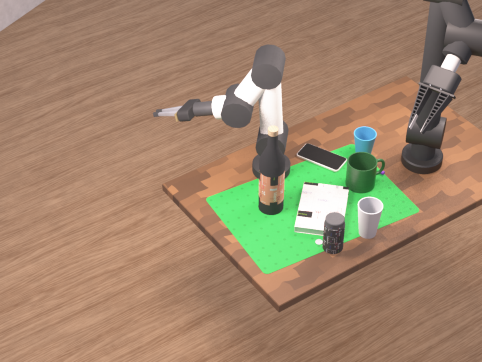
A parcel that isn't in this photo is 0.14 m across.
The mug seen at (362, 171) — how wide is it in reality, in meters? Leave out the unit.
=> 0.1
